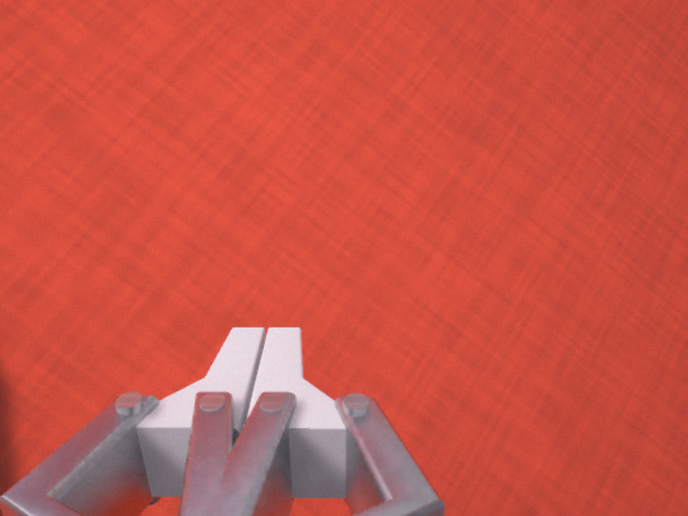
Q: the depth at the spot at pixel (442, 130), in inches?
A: 11.1 in
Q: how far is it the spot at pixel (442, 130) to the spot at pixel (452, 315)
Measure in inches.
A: 3.9 in
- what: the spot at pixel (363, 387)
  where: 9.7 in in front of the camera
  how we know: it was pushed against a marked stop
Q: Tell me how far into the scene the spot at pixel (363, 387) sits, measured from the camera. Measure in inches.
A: 9.7 in
